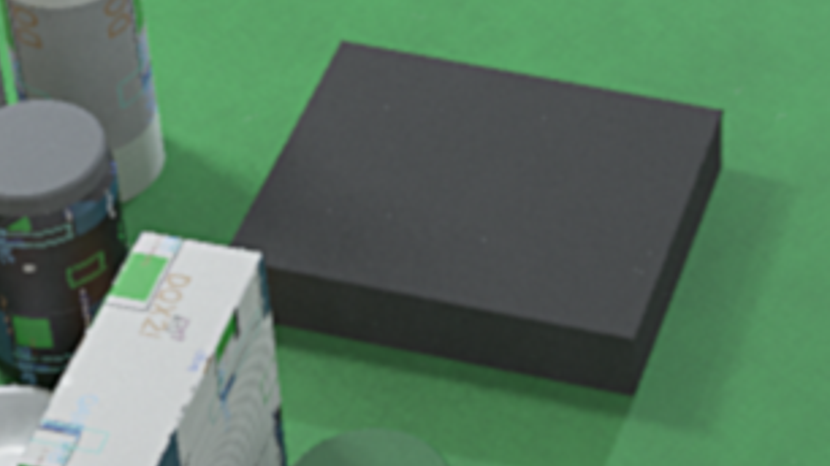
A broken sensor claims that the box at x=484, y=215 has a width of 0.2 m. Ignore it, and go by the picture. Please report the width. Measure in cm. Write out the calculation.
Distance ≈ 169.5 cm
Endpoints: (268, 171), (686, 254)
Size in pixels = √((686 - 268)² + (254 - 171)²) = 426 px
Focal length ≈ 3080 px
Real size = distance × size in pixels / focal length = 169.5 × 426 / 3080 = 23.4 cm
